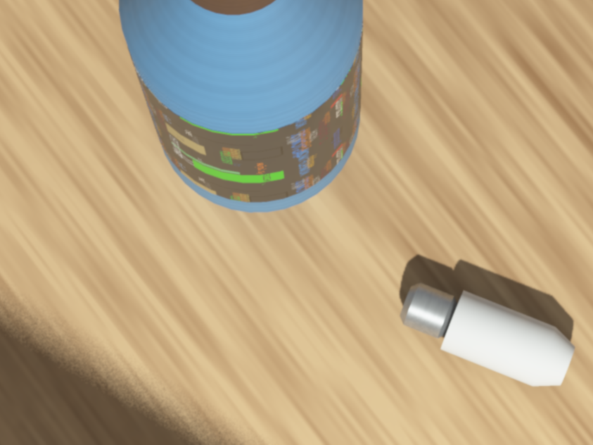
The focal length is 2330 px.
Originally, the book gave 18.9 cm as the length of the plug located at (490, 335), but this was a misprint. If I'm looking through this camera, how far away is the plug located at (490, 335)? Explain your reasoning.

Physical size ~ 4.8 cm
Edges: (405, 301), (568, 366)
Size in pixels = sqrt((568 - 405)**2 + (366 - 301)**2) = 175 px
Depth = focal length * physical size / size in pixels = 2330 * 4.8 / 175 = 63.9 cm
